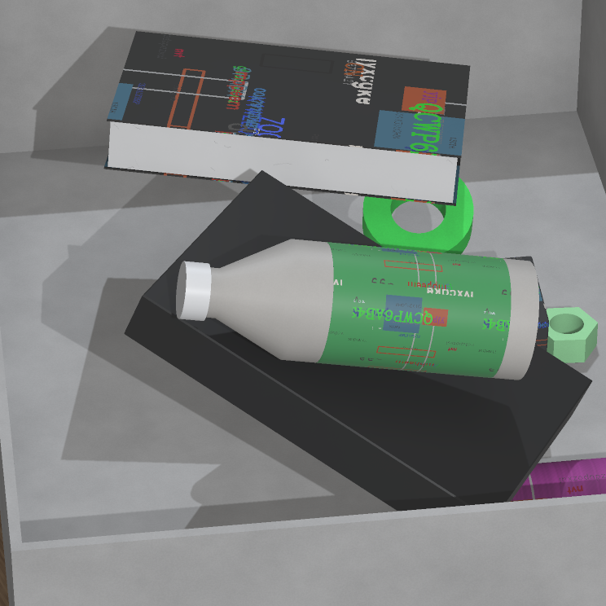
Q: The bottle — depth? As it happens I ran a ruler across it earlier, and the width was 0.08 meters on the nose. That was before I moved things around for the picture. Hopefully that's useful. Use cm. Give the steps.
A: Actual size = 8.0 cm, as given
Edge pixels: (351, 365), (362, 245)
Size in the image = sqrt((362 - 351)**2 + (365 - 245)**2) = 121 px
Focal length ~ 3580 px
Distance = focal length * actual size / size in the image = 3580 * 8.0 / 121 = 236.7 cm
